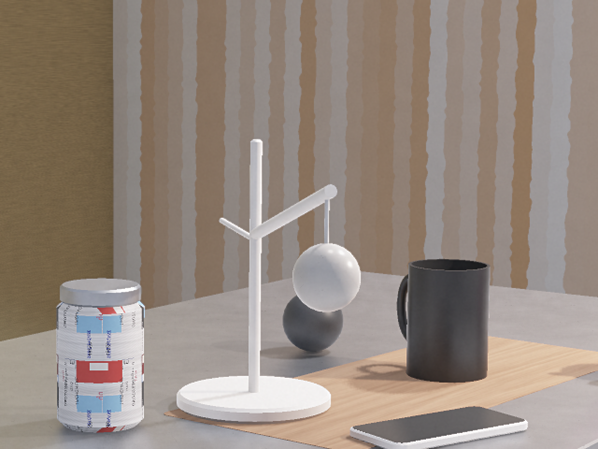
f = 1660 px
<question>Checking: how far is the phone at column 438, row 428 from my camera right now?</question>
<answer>1.44 meters</answer>
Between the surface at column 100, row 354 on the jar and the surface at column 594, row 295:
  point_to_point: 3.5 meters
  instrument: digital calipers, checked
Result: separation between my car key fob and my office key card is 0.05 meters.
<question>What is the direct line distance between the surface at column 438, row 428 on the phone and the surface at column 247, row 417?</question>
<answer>0.16 meters</answer>
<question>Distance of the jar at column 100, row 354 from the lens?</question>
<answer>1.35 meters</answer>
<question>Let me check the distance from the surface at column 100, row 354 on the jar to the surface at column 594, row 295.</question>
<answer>3.5 meters</answer>
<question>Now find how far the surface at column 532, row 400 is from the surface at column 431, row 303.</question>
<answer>0.14 meters</answer>
